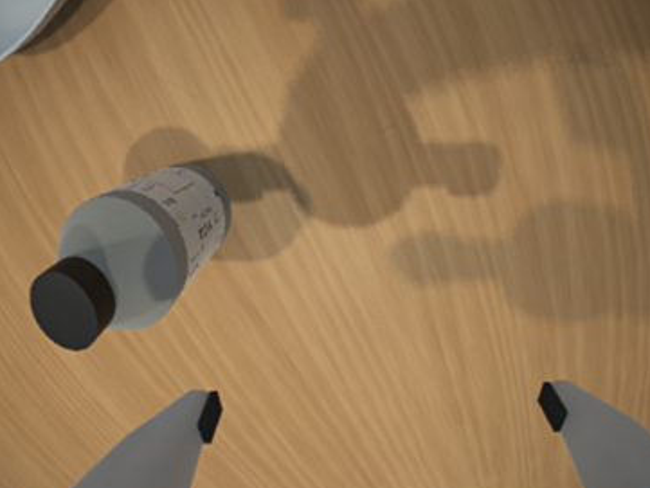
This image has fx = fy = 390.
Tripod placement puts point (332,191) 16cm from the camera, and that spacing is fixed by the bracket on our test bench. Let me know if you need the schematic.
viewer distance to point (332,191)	16cm.
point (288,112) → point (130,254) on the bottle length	8.7cm.
